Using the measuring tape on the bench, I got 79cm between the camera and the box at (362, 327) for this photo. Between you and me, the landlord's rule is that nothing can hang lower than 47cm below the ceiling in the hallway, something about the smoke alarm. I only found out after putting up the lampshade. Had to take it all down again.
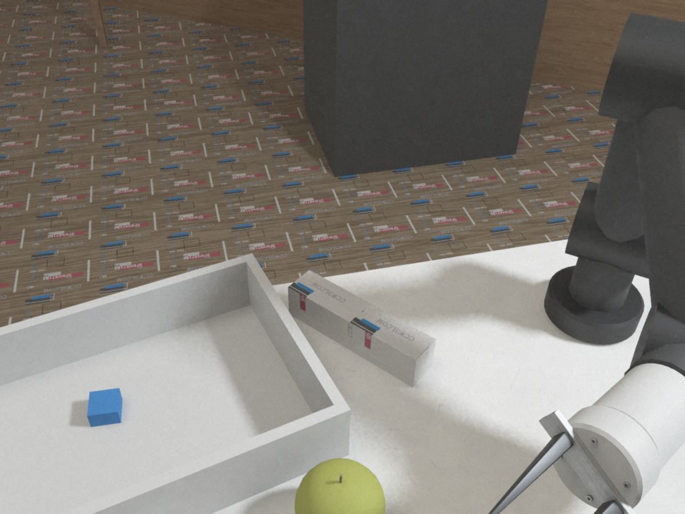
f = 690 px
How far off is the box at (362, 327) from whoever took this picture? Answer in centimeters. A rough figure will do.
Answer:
79cm
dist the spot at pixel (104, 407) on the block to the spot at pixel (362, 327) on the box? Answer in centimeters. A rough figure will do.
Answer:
~29cm
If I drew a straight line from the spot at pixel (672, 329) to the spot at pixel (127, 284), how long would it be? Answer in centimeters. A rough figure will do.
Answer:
~197cm
